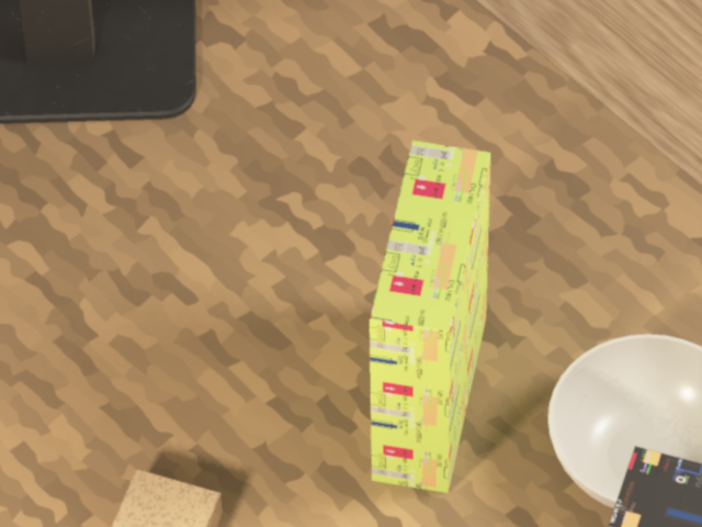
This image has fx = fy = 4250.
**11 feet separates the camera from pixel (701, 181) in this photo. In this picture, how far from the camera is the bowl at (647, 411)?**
The bowl at (647, 411) sits 8.7 feet from the camera.

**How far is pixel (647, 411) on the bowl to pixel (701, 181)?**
In the real scene, pixel (647, 411) on the bowl and pixel (701, 181) are separated by 2.4 feet, point to point.

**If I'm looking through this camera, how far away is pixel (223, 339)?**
The camera is separated from pixel (223, 339) by 8.8 feet.

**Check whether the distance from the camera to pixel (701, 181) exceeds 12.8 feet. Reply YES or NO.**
NO.

